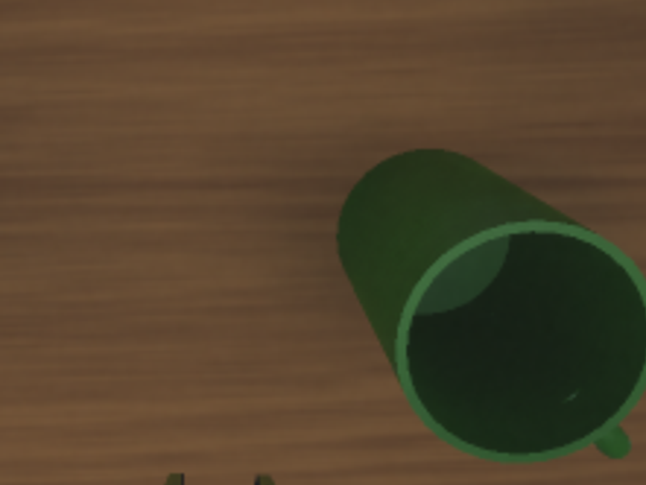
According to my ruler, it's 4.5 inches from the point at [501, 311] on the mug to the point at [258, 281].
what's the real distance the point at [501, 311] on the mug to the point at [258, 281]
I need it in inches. 4.5
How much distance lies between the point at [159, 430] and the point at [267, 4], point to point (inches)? 8.9
